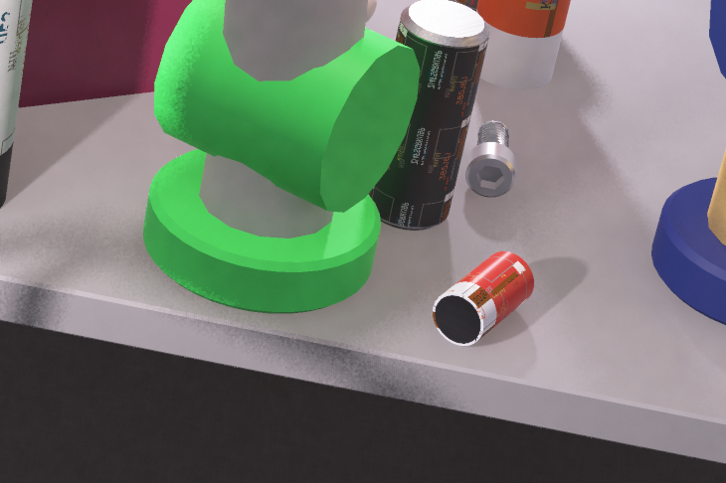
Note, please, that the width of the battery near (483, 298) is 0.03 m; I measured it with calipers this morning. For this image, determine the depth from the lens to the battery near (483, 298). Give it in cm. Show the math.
Real size ≈ 3.0 cm (from the question)
Opposite edges: (465, 275), (501, 320)
Size in the image = √((501 − 465)² + (320 − 275)²) = 58 px
Focal length ≈ 2680 px
Distance = focal length × real size / size in the image = 2680 × 3.0 / 58 = 138.6 cm
